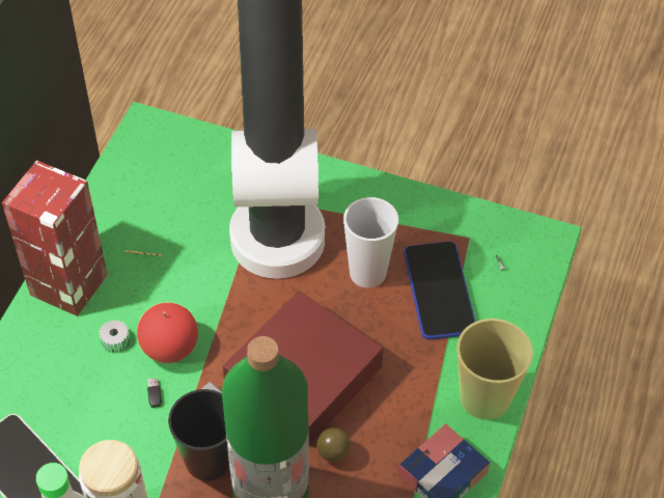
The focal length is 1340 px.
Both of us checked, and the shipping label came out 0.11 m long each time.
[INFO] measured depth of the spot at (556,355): 2.76 m.
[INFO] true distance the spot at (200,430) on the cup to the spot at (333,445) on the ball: 0.16 m.
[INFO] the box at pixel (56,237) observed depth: 1.56 m.
